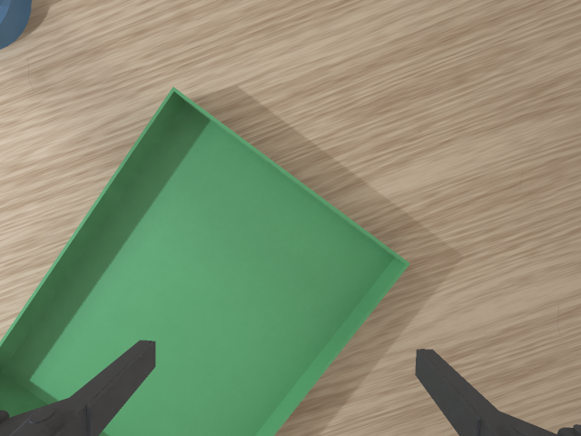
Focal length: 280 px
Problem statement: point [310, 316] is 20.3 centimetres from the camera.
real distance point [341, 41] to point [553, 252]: 21 centimetres
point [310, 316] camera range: 20.3 centimetres
